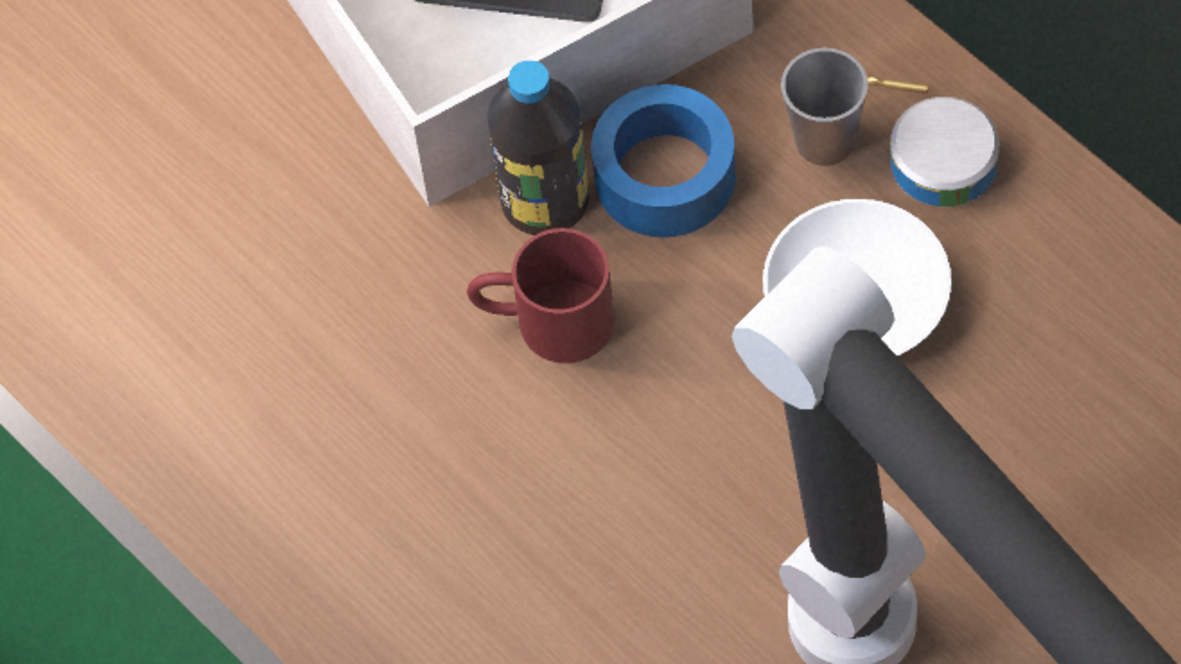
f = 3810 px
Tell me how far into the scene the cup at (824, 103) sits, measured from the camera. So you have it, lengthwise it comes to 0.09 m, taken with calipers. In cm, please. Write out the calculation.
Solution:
Physical size = 9.0 cm, as given
Endpoints: (824, 49), (824, 164)
Size in pixels = 164 - 49 = 115 px
Distance from the camera = focal length * physical size / size in pixels = 3810 * 9.0 / 115 = 298.2 cm
